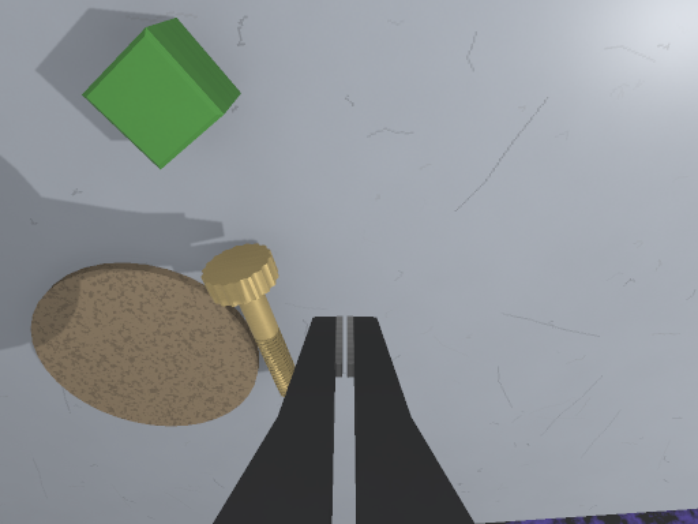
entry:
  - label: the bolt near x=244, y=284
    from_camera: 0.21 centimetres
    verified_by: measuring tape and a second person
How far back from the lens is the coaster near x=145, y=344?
17.8 centimetres
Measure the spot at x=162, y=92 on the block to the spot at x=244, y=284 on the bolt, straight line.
5.9 centimetres
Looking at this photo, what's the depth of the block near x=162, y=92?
10.5 centimetres
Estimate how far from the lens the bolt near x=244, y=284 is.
Roughly 13.9 centimetres. The 0.21 centimetres figure must have the wrong number or unit.
